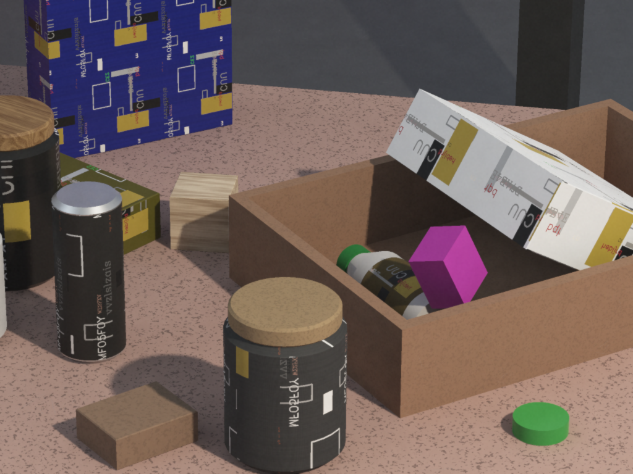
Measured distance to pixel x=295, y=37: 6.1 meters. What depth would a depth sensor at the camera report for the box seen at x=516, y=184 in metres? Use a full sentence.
The range from the camera to the box seen at x=516, y=184 is 2.82 meters.
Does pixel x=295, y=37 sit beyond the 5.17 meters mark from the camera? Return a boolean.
true
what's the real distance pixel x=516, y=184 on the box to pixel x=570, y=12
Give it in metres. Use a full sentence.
As the crow flies, pixel x=516, y=184 on the box to pixel x=570, y=12 is 2.29 meters.
